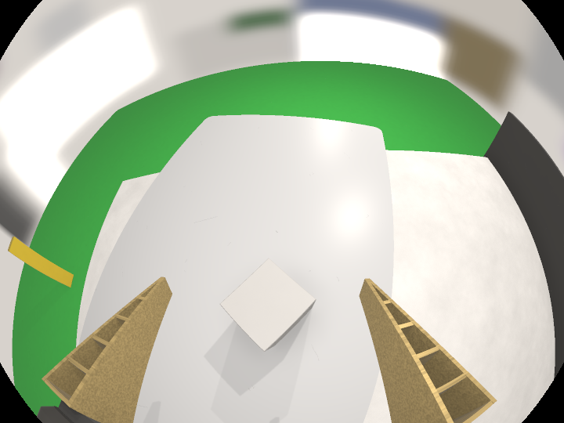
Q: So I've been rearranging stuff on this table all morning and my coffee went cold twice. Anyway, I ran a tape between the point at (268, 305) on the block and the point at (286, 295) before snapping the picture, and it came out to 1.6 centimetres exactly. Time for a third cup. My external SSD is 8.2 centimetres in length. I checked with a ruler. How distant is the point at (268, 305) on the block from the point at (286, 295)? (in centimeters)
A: 1.6 centimetres
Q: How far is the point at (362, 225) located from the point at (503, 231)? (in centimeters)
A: 30.7 centimetres
